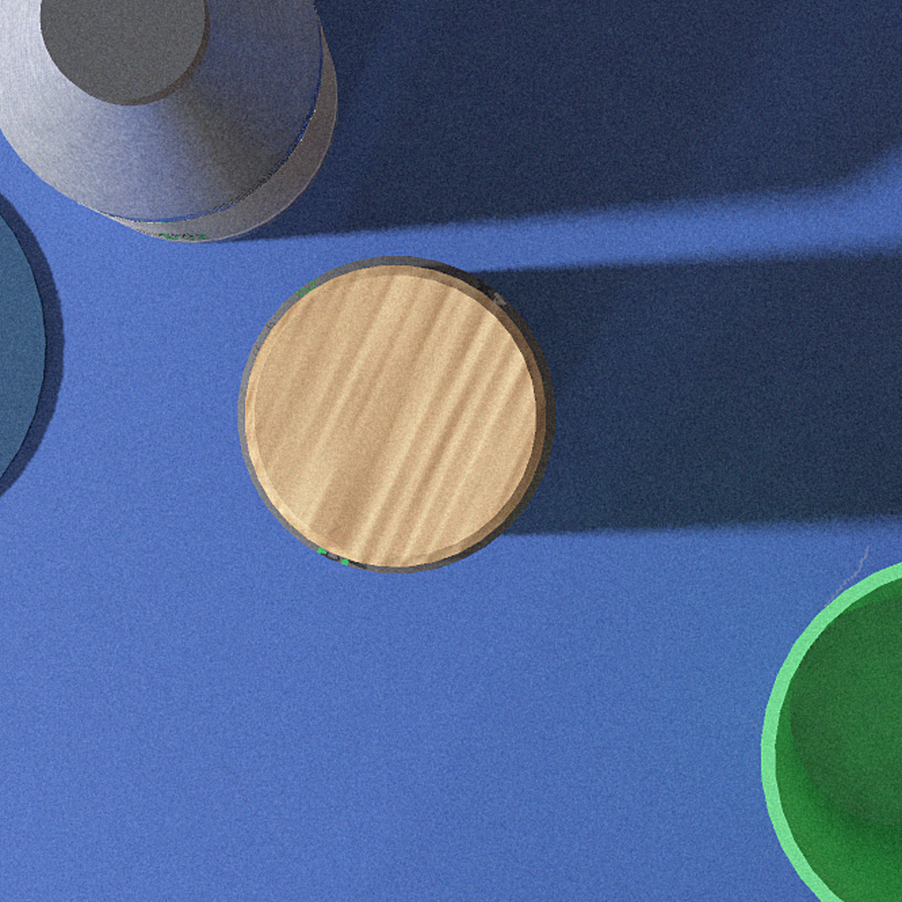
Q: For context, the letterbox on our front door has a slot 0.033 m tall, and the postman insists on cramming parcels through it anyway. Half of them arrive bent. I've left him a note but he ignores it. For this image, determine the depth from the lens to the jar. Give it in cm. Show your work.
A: Real size ~ 6.1 cm
Edge pixels: (239, 414), (554, 414)
Size in pixels = 554 - 239 = 315 px
Focal length ~ 3090 px
Distance from the camera = focal length * real size / size in pixels = 3090 * 6.1 / 315 = 59.8 cm
